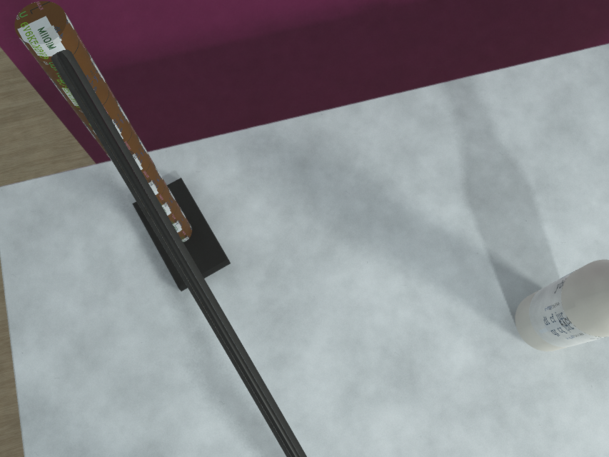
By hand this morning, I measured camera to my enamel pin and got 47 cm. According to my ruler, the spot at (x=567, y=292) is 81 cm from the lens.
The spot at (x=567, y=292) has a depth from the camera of 81 cm.
